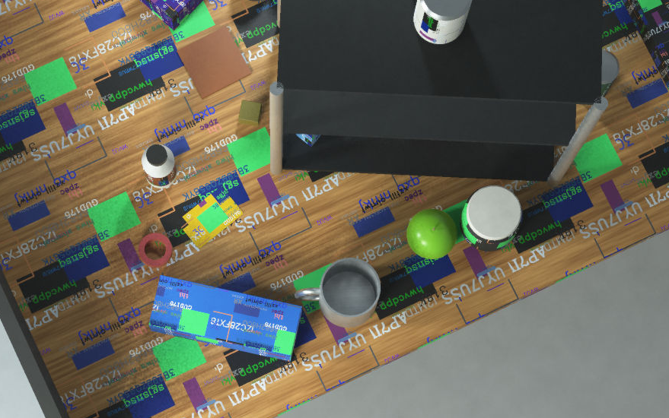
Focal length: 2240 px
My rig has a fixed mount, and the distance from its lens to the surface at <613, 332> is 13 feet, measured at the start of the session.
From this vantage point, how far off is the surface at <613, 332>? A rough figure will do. Measured from the camera, the surface at <613, 332> is 13 feet away.
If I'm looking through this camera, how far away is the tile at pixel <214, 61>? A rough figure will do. The tile at pixel <214, 61> is at a depth of 11 feet.
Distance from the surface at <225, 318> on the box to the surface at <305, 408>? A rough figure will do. From the surface at <225, 318> on the box to the surface at <305, 408> it is 2 feet.
